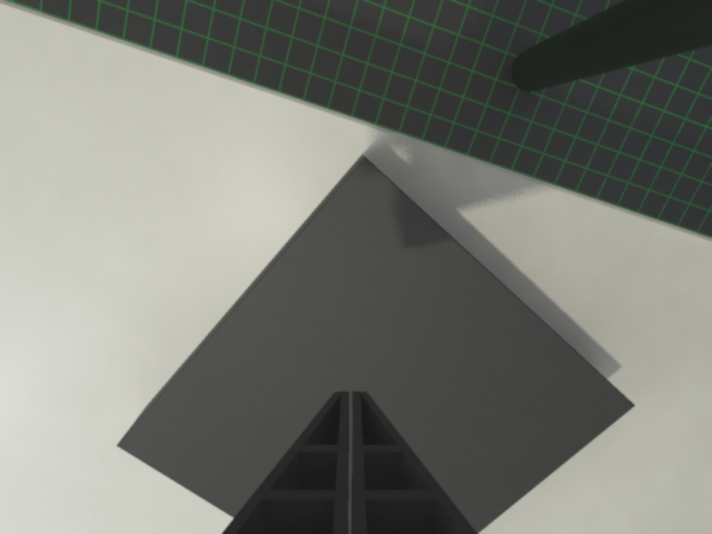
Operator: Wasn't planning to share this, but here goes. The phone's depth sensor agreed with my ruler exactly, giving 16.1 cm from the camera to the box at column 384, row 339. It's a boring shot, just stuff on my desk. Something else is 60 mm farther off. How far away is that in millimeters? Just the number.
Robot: 221
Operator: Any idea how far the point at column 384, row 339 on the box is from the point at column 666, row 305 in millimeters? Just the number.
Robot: 135
